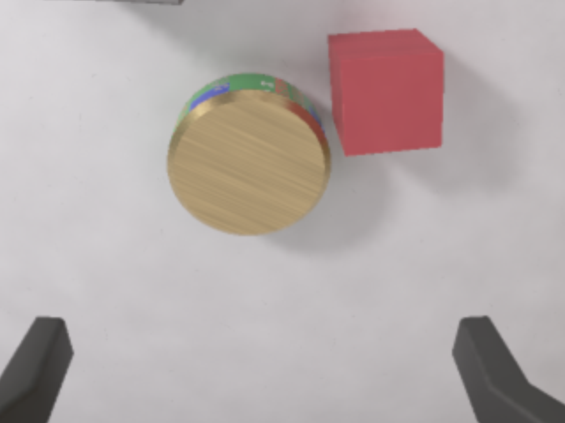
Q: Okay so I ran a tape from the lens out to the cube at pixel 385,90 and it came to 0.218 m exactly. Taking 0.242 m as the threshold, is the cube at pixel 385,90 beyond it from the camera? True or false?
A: false
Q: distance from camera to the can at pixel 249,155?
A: around 0.244 m
